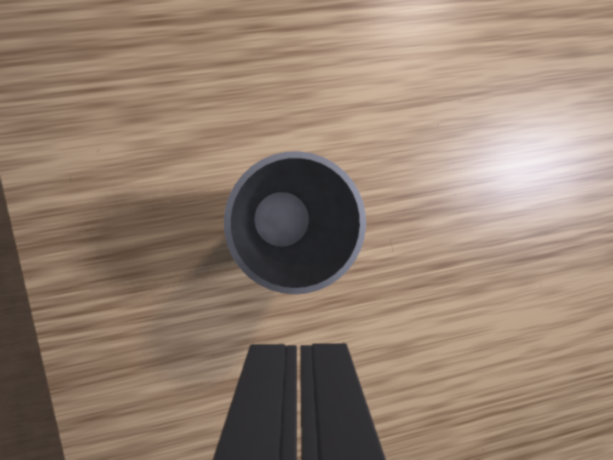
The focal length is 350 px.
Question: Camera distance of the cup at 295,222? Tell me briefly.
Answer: Roughly 263 mm.

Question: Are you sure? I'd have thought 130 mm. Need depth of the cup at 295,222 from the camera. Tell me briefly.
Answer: Roughly 263 mm from the viewpoint.

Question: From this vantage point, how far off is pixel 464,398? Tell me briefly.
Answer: I'd say 293 mm.

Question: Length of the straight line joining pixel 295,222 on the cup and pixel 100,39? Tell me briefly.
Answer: approx 184 mm

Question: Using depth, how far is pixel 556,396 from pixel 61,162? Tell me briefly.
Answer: That's roughly 436 mm.

